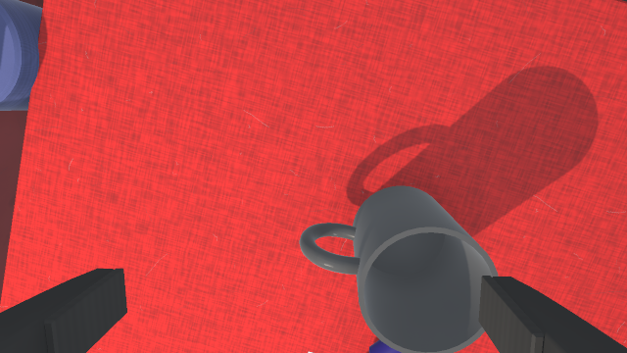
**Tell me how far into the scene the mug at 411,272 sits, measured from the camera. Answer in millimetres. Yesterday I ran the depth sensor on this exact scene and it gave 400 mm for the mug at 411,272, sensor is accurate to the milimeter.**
400 mm

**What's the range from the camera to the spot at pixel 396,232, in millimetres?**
approx. 267 mm

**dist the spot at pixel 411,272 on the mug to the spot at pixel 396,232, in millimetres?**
approx. 151 mm

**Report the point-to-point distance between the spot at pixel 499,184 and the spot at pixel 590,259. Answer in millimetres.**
approx. 117 mm

